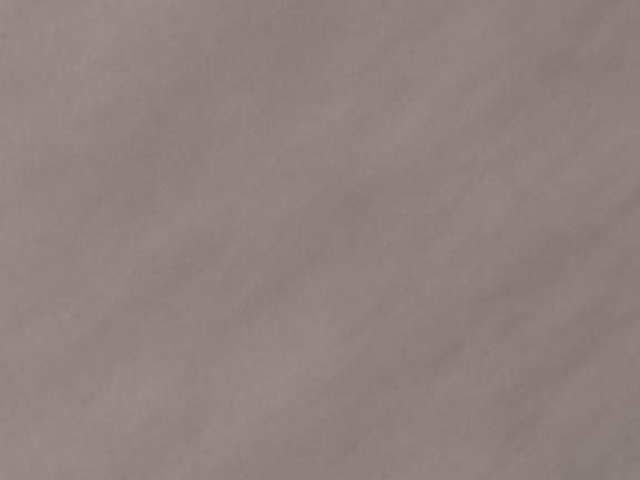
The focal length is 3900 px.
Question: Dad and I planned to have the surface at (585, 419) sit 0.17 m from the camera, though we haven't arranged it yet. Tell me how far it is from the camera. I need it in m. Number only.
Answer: 0.919

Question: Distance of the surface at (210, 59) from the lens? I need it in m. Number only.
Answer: 0.576

